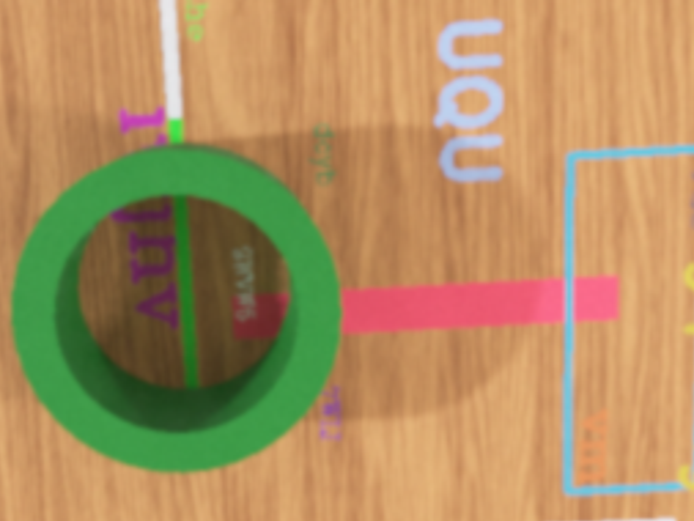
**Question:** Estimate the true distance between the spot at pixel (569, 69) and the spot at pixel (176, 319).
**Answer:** About 16.2 centimeters.

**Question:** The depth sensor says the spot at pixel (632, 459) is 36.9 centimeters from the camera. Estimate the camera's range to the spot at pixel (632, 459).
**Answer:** 36.9 centimeters.

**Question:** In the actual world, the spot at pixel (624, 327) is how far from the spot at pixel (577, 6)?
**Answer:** About 11.4 centimeters.

